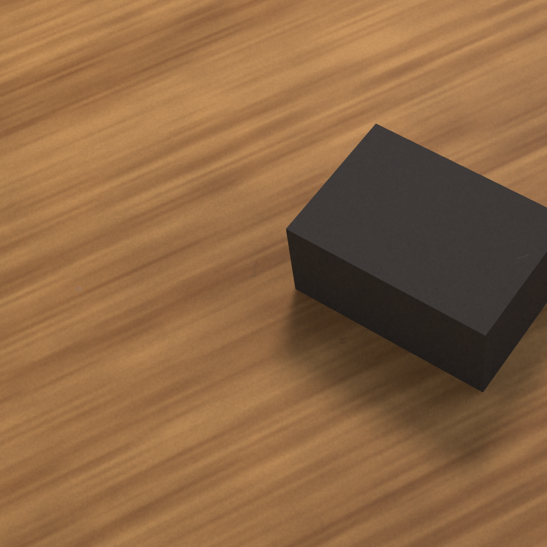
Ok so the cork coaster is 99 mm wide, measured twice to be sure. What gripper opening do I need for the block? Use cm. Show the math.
Depth ≈ 40.2 cm
Opposite edges: (318, 191), (539, 312)
Apparent span = √((539 - 318)² + (312 - 191)²) = 252 px
Focal length ≈ 1430 px
Actual span = depth · apparent span / focal length = 40.2 · 252 / 1430 = 7.1 cm
